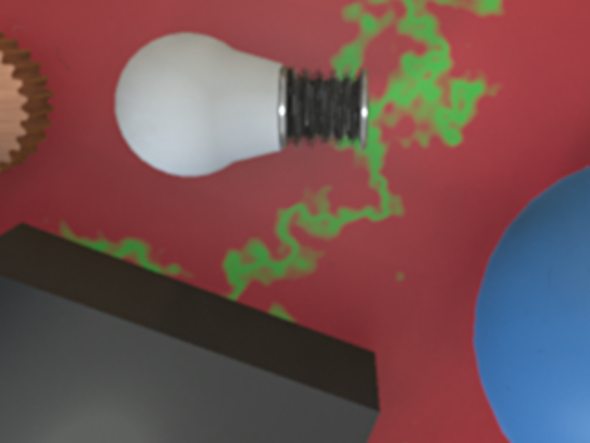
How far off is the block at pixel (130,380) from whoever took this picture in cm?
15.8

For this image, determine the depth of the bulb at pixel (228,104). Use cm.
15

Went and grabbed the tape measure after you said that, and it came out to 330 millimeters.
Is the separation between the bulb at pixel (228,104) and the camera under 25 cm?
No.

